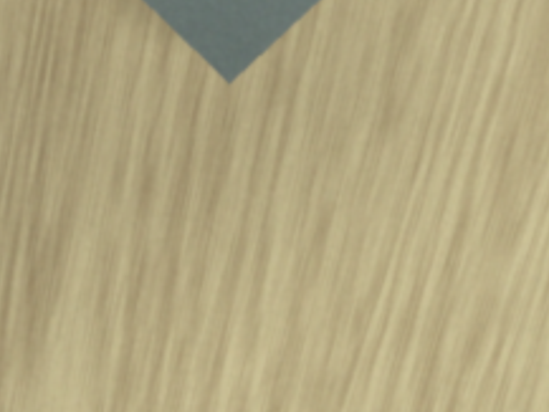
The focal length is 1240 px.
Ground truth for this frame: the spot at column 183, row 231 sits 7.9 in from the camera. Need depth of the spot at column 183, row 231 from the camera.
7.9 in
